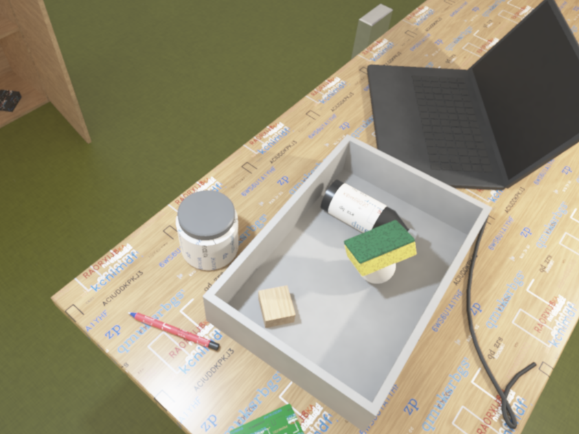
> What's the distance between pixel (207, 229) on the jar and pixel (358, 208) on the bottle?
about 9.6 inches
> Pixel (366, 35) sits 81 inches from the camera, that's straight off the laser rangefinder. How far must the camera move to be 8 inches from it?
73 inches
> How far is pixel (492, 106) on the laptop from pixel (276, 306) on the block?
about 23.7 inches
